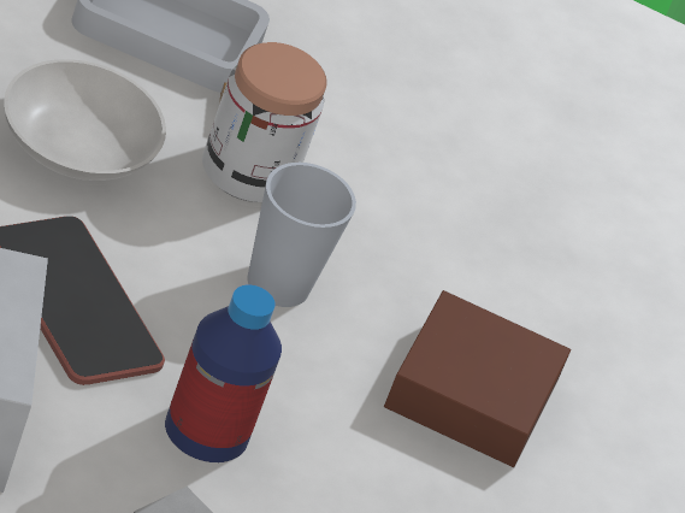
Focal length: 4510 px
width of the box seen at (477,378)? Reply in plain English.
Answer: The width across the box seen at (477,378) works out to 0.1 m.
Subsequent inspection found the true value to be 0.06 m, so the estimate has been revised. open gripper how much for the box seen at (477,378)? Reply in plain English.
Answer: The box seen at (477,378) has a width of 0.06 m.
